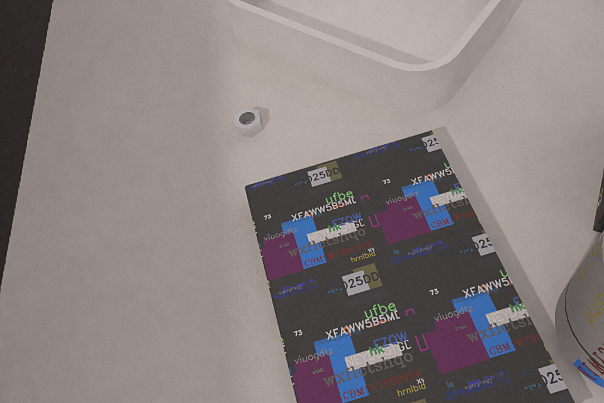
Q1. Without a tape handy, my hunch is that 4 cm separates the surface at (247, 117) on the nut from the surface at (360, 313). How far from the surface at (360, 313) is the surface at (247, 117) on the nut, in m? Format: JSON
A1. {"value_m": 0.186}

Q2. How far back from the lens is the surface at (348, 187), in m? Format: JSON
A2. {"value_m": 0.347}

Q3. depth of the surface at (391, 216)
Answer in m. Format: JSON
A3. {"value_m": 0.331}

